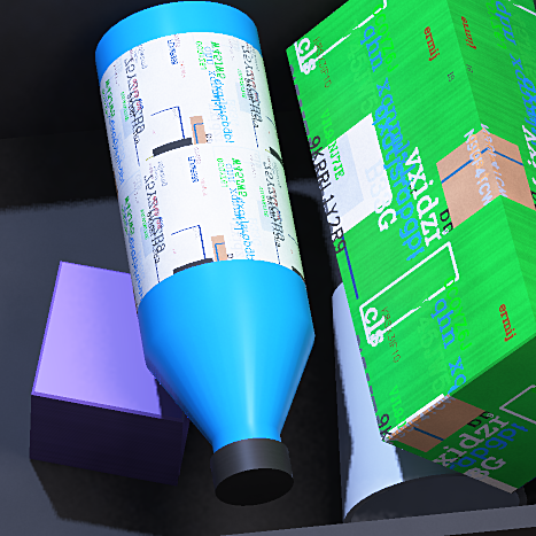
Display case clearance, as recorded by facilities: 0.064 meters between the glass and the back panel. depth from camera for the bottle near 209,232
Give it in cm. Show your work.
Physical span ≈ 6.5 cm
Edges: (130, 268), (296, 239)
Apparent span = √((296 - 130)² + (268 - 239)²) = 169 px
Focal length ≈ 4530 px
Distance = focal length · physical span / apparent span = 4530 · 6.5 / 169 = 174.2 cm
